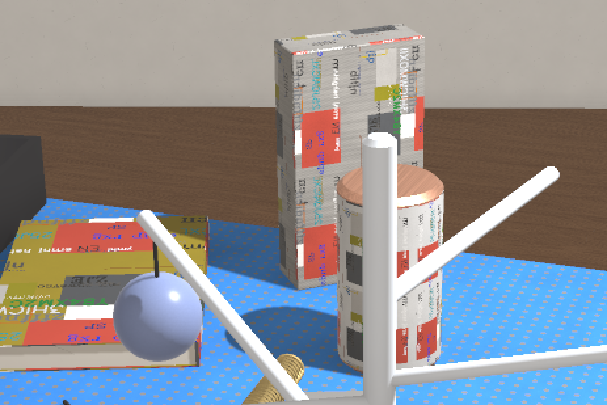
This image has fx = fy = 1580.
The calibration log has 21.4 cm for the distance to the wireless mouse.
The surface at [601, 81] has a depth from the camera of 377.6 cm.
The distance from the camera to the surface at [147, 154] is 357.4 cm.
